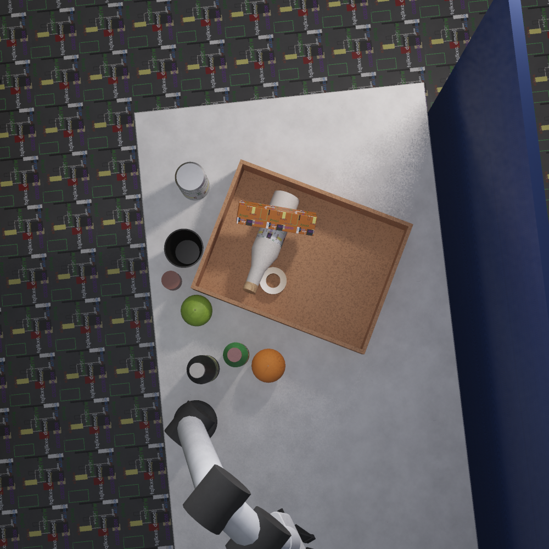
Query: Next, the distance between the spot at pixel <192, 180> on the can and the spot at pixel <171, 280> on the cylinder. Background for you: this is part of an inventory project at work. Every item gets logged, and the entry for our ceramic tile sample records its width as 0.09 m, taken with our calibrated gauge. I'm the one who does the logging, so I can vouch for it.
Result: about 0.23 m
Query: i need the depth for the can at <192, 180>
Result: about 2.12 m
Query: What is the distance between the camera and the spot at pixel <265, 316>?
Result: about 2.14 m
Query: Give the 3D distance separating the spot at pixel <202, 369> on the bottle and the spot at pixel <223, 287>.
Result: about 0.29 m
